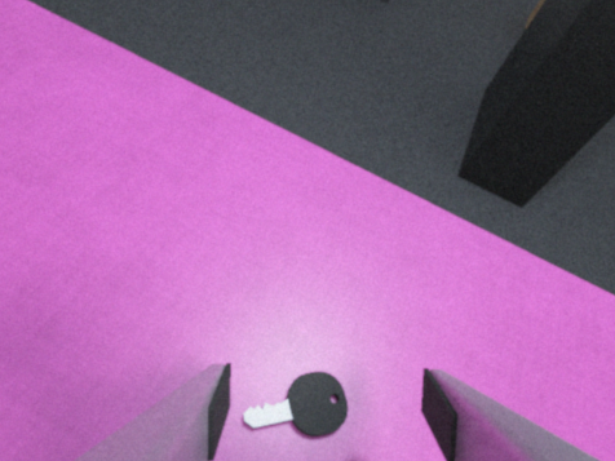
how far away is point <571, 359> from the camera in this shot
around 0.236 meters
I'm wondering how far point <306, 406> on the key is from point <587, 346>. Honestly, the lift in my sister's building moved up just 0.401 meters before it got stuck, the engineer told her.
around 0.161 meters
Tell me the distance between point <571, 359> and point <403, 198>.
around 0.123 meters
